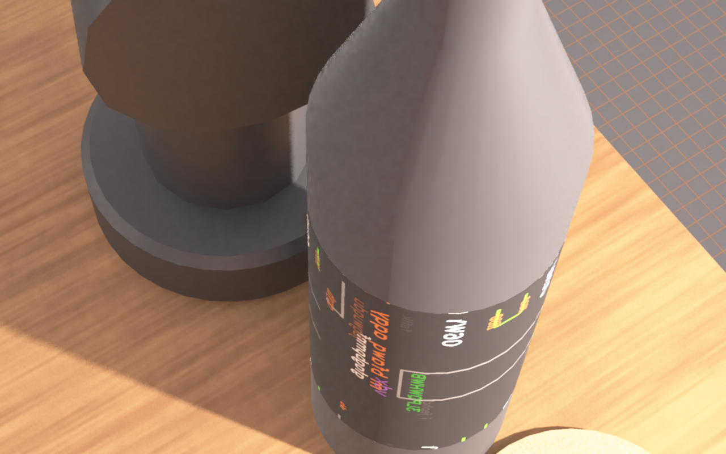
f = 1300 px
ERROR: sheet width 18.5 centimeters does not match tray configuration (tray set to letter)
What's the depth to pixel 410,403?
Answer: Approximately 41.2 centimeters.
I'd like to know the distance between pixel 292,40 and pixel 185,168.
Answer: Close to 10.2 centimeters.
